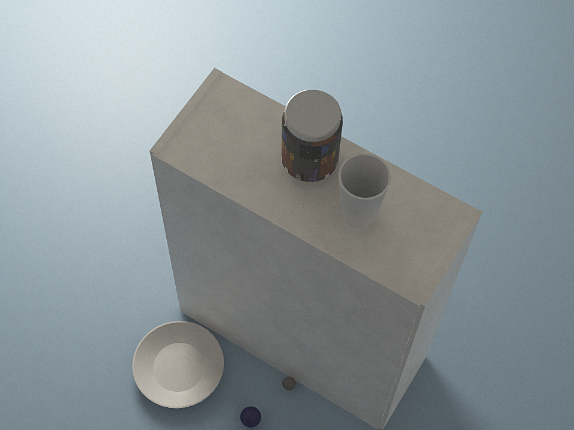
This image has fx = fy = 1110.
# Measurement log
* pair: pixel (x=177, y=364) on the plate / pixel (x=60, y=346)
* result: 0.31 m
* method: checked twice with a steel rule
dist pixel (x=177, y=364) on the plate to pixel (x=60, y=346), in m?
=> 0.31 m
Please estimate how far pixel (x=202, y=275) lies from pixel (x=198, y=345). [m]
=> 0.35 m
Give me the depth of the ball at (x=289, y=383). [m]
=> 2.81 m
